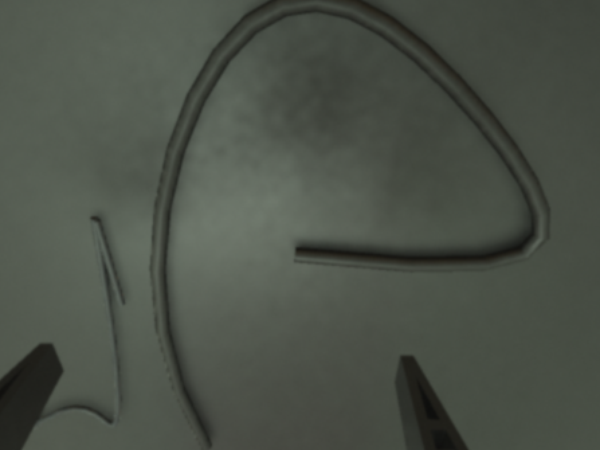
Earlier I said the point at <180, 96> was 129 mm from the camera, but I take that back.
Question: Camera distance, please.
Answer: 157 mm, roughly.

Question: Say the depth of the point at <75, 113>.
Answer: The depth is 161 mm.

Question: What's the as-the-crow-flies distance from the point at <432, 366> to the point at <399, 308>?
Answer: Straight line: 46 mm.

